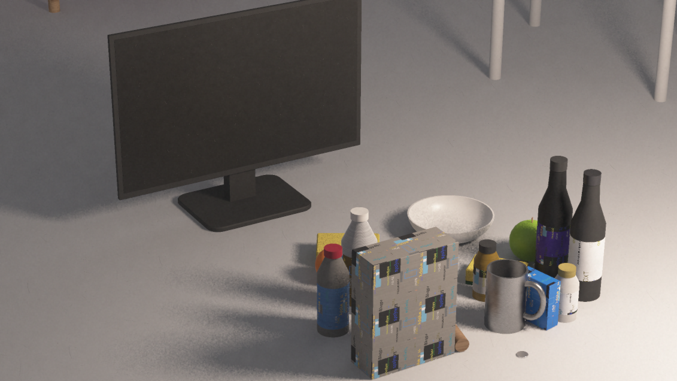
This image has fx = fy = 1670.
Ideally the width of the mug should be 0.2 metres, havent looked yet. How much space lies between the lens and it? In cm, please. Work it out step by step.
Actual span ≈ 9.9 cm
Endpoints: (486, 295), (545, 298)
Span in the image = sqrt((545 - 486)^2 + (298 - 295)^2) = 59 px
Distance = focal length * actual span / span in the image = 1670 * 9.9 / 59 = 280.2 cm
